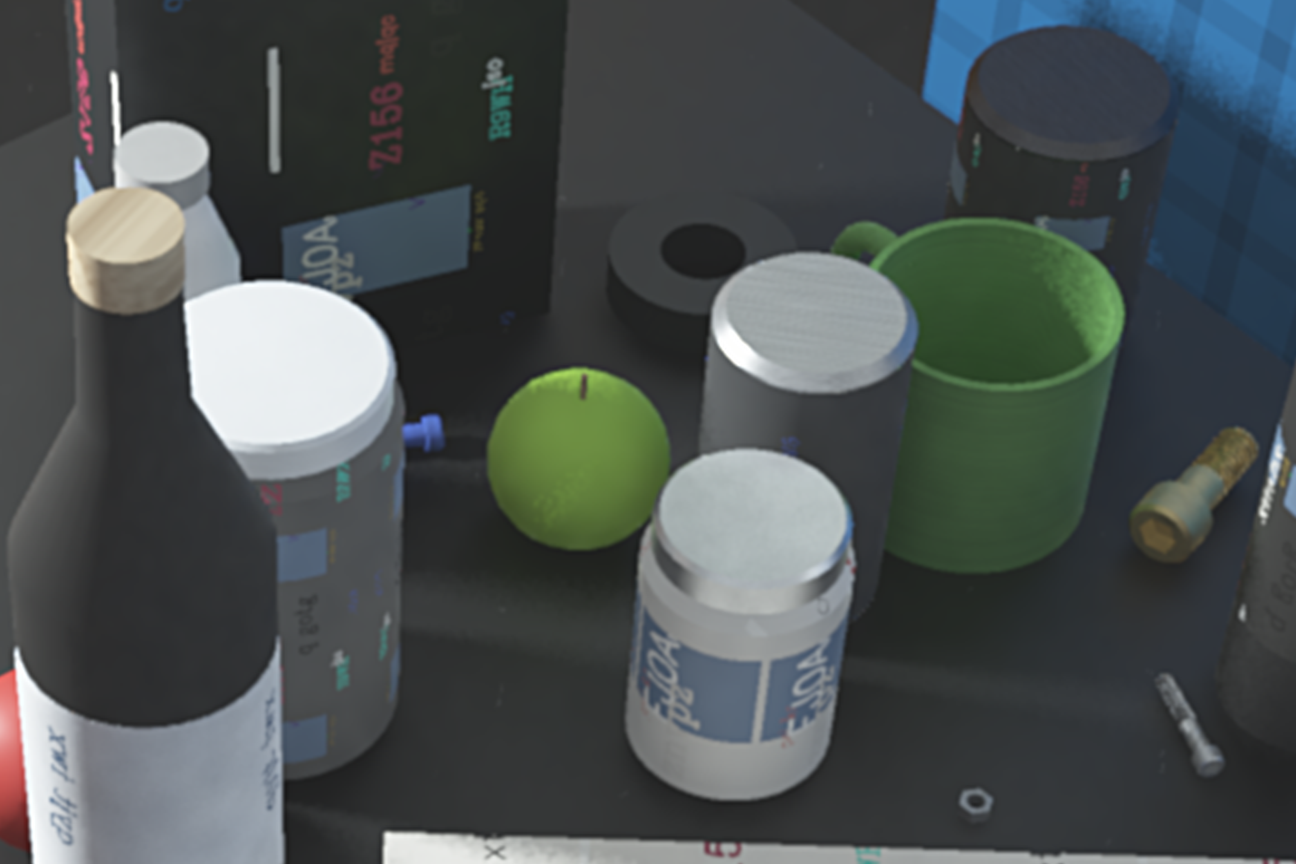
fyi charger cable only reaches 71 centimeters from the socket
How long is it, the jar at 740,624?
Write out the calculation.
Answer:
Distance from the camera ~ 121.0 cm
Endpoints: (725, 798), (757, 452)
Apparent span = sqrt((757 - 725)**2 + (798 - 452)**2) = 347 px
Focal length ~ 3760 px
Physical span = distance from the camera * apparent span / focal length = 121.0 * 347 / 3760 = 11.2 cm
